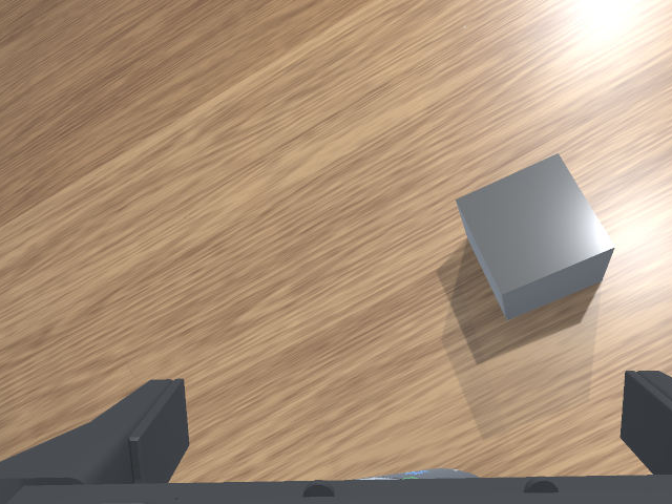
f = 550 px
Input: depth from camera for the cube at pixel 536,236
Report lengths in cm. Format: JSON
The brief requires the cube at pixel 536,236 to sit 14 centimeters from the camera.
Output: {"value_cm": 20.3}
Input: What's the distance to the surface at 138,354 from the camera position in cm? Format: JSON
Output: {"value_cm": 29.5}
